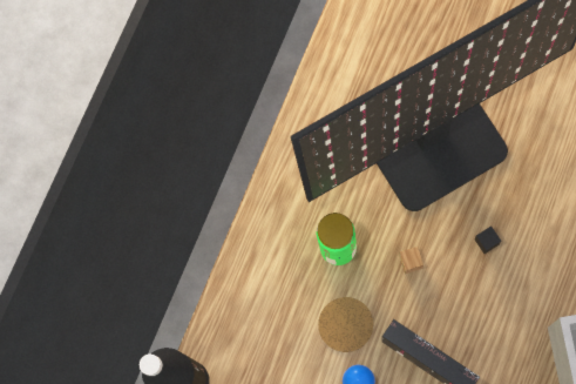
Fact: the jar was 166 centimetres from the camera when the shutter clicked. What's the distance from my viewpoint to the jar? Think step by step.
Distance from the camera ≈ 166.0 cm, as given
So the depth is 166.0 cm.
